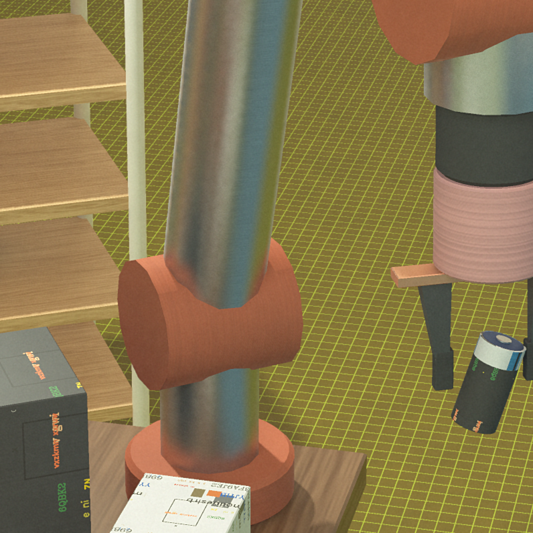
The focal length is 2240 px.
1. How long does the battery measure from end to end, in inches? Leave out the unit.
2.1
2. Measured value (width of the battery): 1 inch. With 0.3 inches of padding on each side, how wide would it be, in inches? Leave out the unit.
1.6
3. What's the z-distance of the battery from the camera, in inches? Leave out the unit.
46.3
